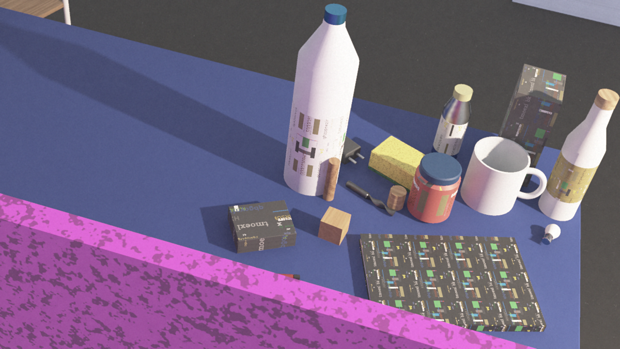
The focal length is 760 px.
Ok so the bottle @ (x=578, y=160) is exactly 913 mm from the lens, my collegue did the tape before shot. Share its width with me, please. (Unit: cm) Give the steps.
Distance from the camera = 91.3 cm (given)
Edges: (562, 145), (599, 162)
Size in the image = sqrt((599 - 562)^2 + (162 - 145)^2) = 41 px
True size = distance from the camera * size in the image / focal length = 91.3 * 41 / 760 = 4.9 cm
